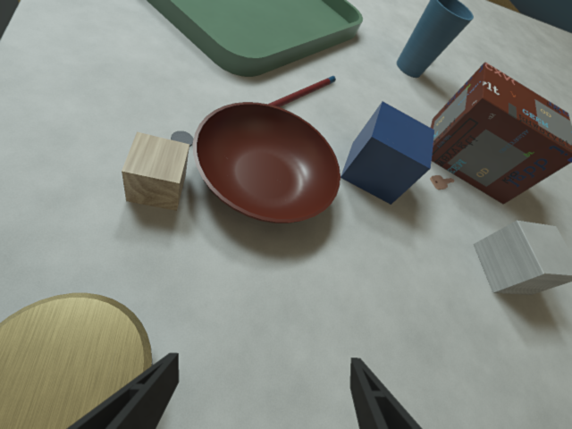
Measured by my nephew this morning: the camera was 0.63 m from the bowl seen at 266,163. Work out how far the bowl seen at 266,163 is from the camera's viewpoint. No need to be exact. 0.63 m
